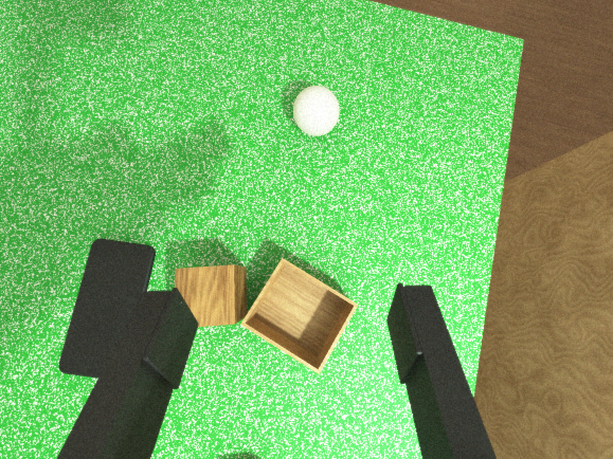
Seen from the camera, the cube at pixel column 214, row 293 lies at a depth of 280 mm.
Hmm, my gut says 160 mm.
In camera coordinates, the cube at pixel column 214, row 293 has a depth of 280 mm.
